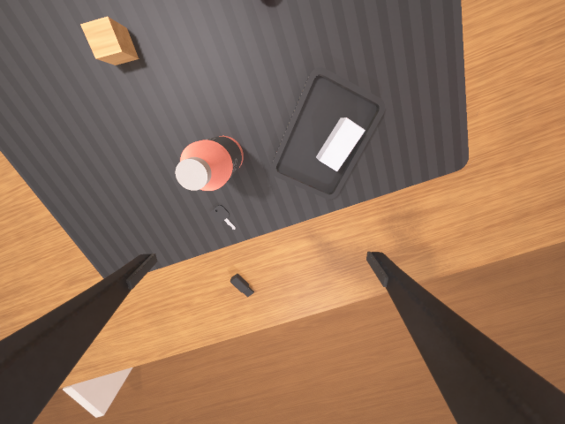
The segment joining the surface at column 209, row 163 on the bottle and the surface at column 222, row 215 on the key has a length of 0.157 m.
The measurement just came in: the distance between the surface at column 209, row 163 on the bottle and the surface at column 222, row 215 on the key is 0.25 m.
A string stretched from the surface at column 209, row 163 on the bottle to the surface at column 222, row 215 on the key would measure 0.25 m.
